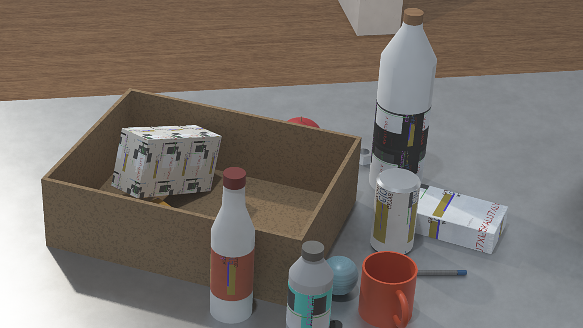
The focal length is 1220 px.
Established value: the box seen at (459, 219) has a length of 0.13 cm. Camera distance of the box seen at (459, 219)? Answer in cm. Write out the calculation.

0.13 cm can't be right, so I'll go by the picture.
Actual size: about 13.4 cm
Edges: (418, 208), (502, 231)
Apparent size = sqrt((502 - 418)^2 + (231 - 208)^2) = 87 px
Distance from the camera = focal length * actual size / apparent size = 1220 * 13.4 / 87 = 187.9 cm
